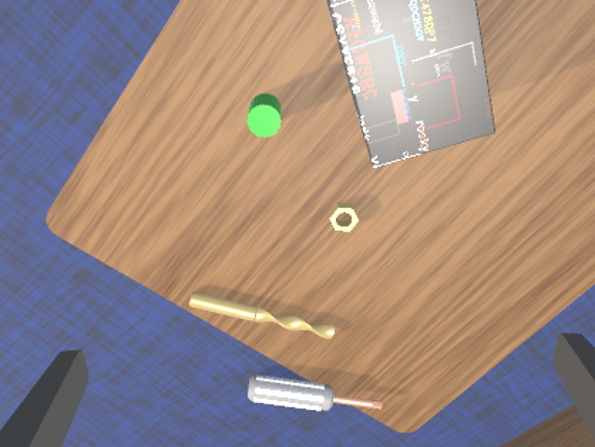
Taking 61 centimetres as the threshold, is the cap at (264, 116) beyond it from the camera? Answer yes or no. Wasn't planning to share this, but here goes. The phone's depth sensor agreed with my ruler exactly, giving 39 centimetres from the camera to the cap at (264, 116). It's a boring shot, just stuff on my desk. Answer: No.
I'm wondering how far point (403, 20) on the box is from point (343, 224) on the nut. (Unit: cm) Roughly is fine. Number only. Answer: 17
